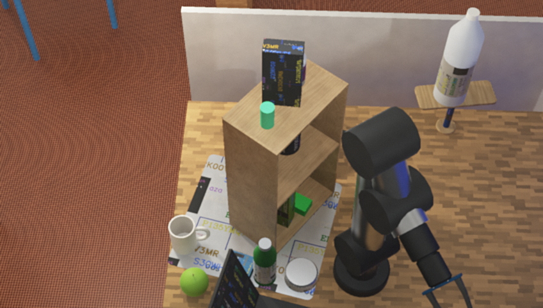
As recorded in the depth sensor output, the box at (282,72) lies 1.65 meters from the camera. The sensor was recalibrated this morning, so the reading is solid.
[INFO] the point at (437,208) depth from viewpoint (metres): 2.12
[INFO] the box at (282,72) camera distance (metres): 1.65
